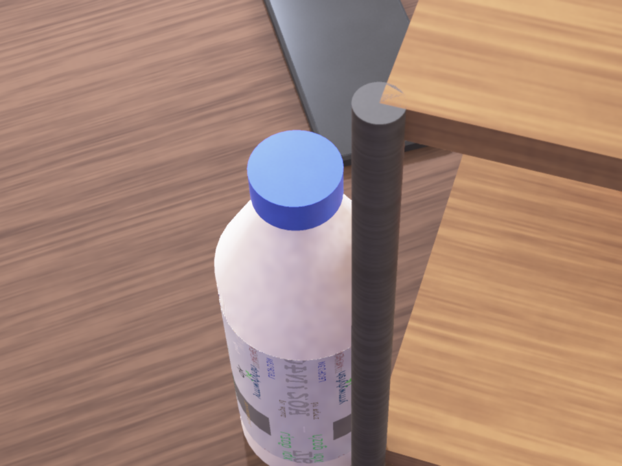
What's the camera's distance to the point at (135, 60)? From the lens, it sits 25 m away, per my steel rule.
I think there's been a mix-up: it looks like 25 in, not 25 m.

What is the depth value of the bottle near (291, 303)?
~15.5 in.

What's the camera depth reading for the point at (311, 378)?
~16.8 in.

